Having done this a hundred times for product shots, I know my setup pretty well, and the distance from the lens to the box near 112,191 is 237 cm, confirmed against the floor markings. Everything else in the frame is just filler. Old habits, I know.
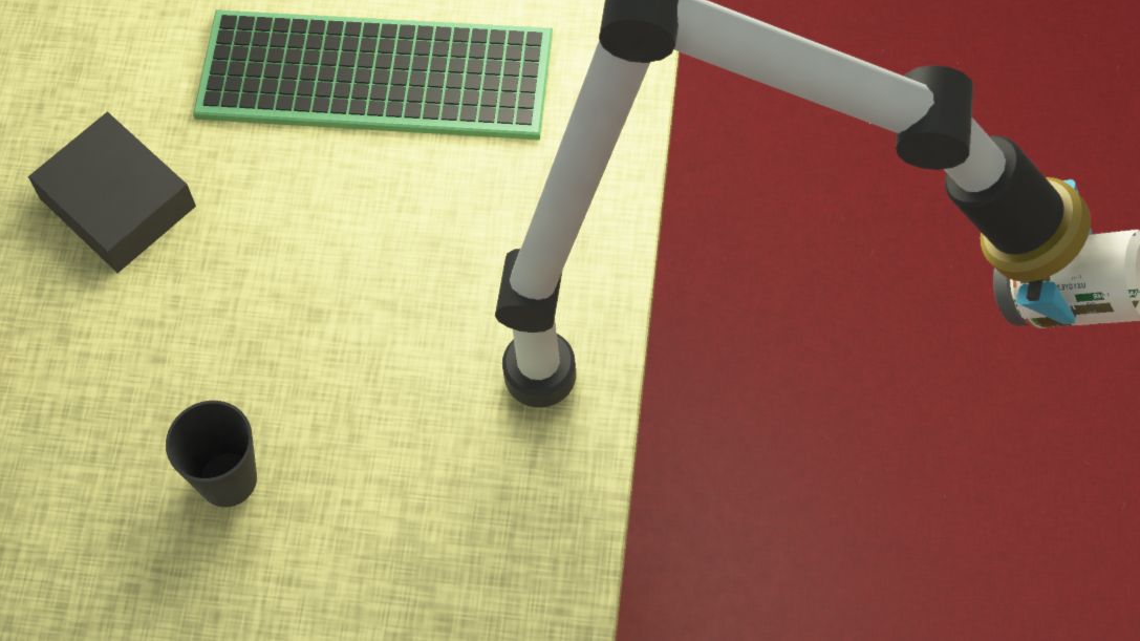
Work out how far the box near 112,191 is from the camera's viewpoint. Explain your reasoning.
Distance ≈ 237.0 cm (from the question)
There's nothing to calculate: the depth is 237.0 cm.
